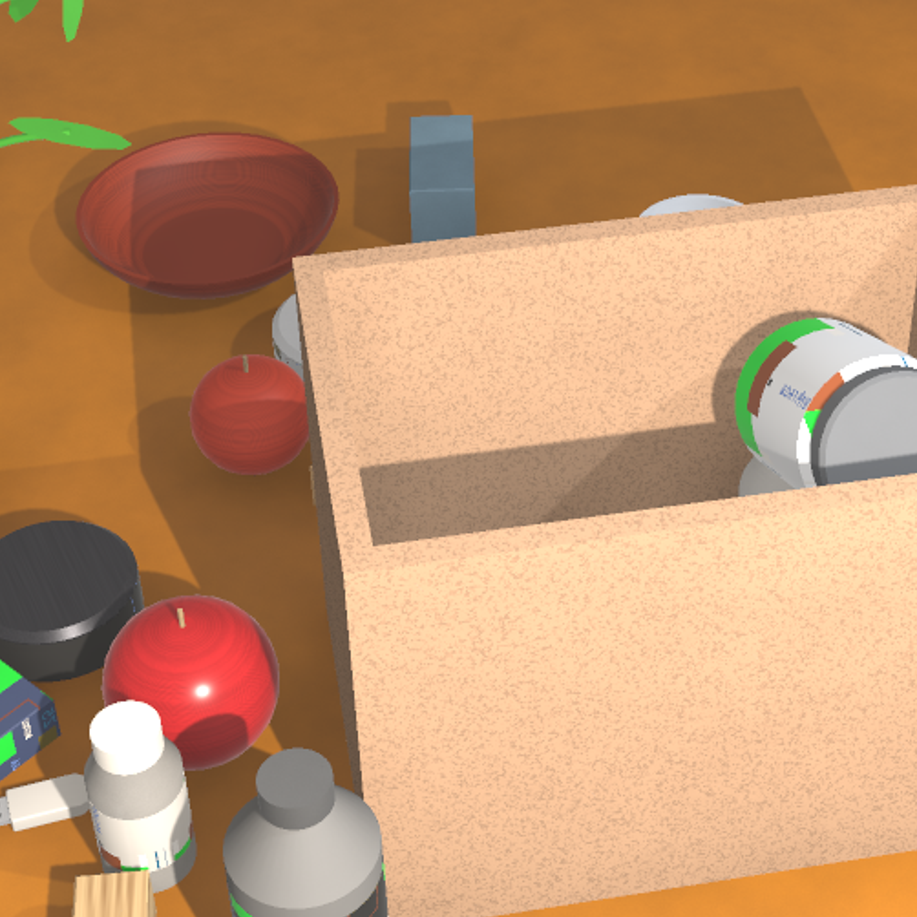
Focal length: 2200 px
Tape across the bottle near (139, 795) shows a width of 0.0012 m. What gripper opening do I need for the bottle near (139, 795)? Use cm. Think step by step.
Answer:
0.0012 m can't be right, so I'll go by the picture.
Depth ≈ 94.1 cm
Opposite edges: (89, 806), (184, 787)
Span in the image = sqrt((184 - 89)^2 + (806 - 787)^2) = 97 px
Actual span = depth * span in the image / focal length = 94.1 * 97 / 2200 = 4.1 cm
